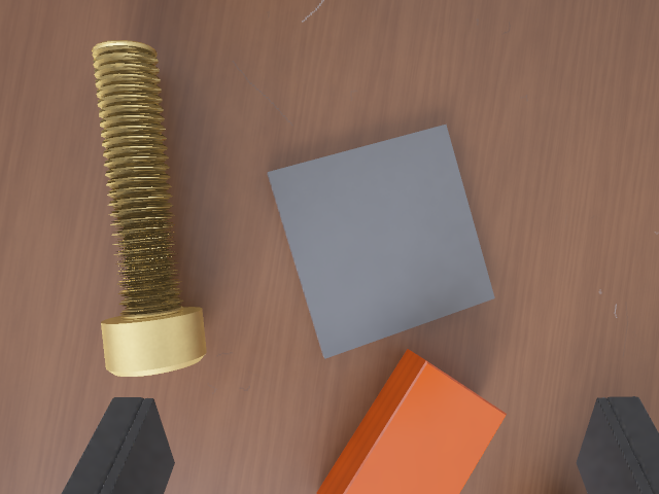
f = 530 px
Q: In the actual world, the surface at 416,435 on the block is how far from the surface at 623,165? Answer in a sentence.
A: I'd say 11.8cm.
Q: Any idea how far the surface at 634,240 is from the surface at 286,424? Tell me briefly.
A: Around 13.5cm, point to point.
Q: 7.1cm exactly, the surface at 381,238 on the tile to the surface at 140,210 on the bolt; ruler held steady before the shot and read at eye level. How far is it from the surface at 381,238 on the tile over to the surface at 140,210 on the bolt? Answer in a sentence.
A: I'll go with the given 7.1cm.
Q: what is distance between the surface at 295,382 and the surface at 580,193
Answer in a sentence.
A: It comes to 11.9cm.
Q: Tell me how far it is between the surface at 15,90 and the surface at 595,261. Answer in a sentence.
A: I get 19.3cm.
